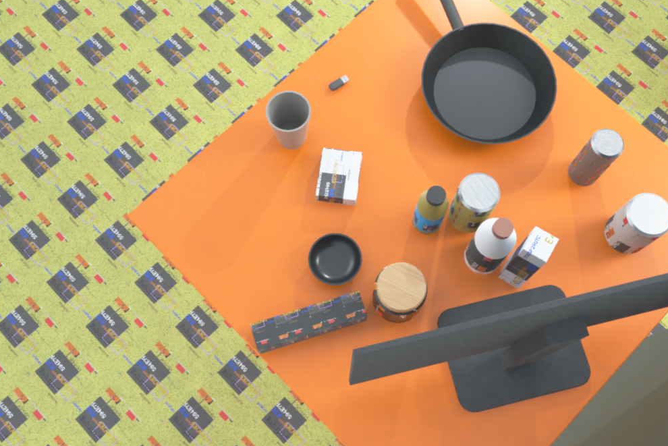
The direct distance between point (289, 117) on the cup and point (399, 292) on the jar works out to 384 millimeters.
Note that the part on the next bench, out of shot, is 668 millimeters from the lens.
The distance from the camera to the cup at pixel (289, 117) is 1315 millimeters.
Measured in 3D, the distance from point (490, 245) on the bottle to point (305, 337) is 328 millimeters.
